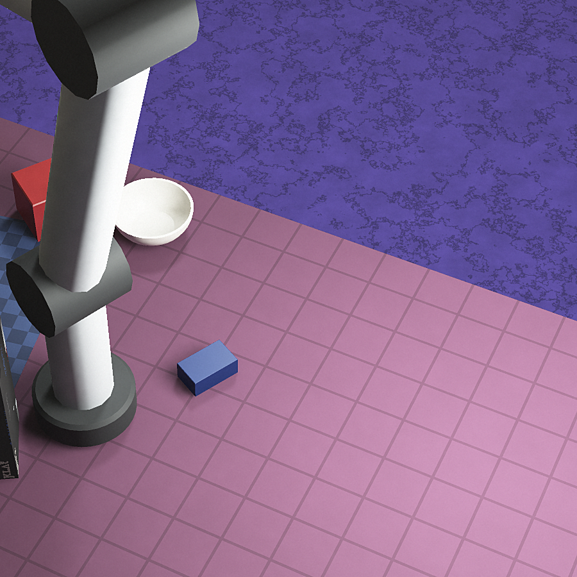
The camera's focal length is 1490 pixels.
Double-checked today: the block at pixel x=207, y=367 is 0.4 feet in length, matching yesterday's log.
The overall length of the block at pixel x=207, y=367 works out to 0.4 feet.
